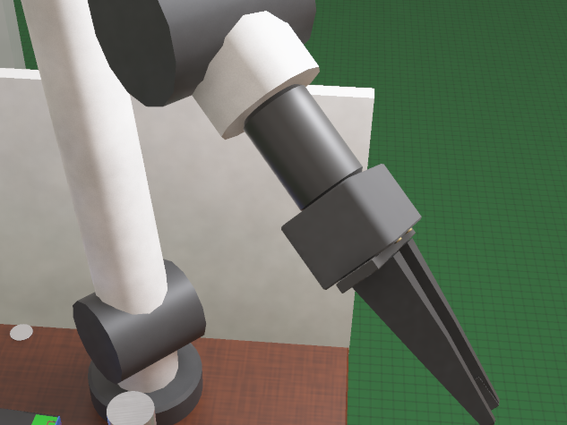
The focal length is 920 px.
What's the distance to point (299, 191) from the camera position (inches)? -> 20.1 inches.
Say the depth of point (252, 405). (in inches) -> 37.7 inches.
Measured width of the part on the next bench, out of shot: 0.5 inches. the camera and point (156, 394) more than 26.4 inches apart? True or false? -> True.
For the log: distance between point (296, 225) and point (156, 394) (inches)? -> 19.5 inches.
